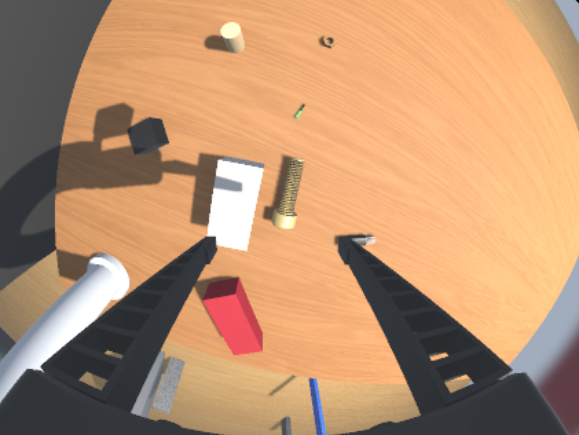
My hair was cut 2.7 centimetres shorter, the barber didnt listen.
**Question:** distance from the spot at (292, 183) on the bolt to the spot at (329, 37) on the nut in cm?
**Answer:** 20.7

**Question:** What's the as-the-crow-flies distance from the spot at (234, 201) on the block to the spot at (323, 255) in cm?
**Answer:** 16.6

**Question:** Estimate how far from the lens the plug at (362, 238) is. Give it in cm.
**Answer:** 33.2

